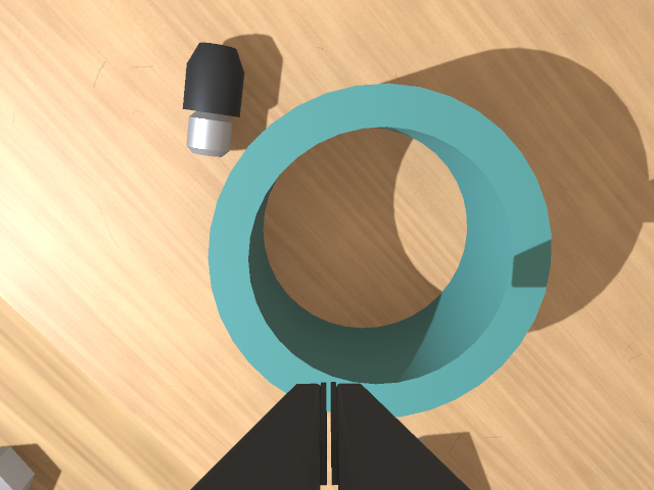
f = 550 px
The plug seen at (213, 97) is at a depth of 177 millimetres.
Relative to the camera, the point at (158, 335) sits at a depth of 212 millimetres.
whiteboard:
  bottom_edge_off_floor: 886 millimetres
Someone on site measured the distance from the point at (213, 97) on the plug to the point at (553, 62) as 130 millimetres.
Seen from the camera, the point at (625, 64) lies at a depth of 214 millimetres.
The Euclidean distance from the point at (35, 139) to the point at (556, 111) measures 204 millimetres.
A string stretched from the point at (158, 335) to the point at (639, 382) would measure 209 millimetres.
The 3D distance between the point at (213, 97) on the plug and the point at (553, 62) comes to 130 millimetres.
